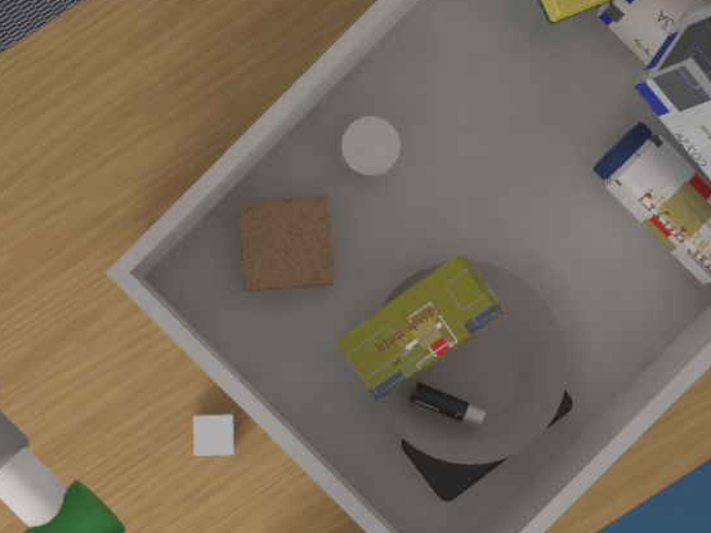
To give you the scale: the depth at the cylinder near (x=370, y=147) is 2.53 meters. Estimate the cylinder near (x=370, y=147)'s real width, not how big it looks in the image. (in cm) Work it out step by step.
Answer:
Distance = 253.0 cm (as stated)
Edge pixels: (340, 147), (399, 147)
Apparent span = 399 - 340 = 59 px
Focal length: about 2190 px
Actual span = distance * apparent span / focal length = 253.0 * 59 / 2190 = 6.8 cm
